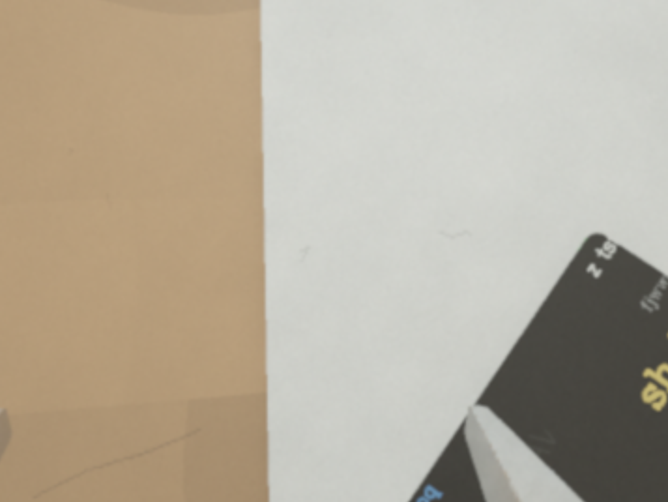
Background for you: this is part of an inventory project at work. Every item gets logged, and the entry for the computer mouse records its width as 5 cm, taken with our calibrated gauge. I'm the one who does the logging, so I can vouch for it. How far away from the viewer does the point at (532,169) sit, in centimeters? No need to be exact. ~16 cm
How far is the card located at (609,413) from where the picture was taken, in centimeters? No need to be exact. ~15 cm
